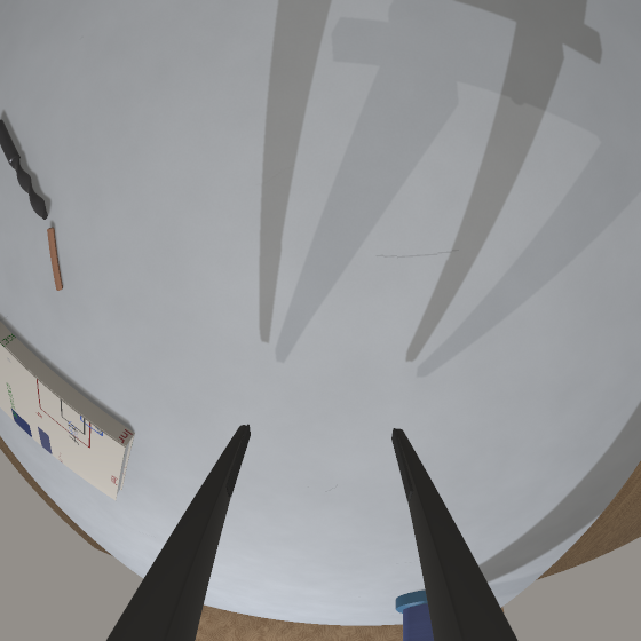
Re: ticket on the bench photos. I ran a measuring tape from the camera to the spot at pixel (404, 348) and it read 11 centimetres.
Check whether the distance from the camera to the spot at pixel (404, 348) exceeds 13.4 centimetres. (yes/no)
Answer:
No
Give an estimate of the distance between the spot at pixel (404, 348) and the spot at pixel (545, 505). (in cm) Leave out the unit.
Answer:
17.5
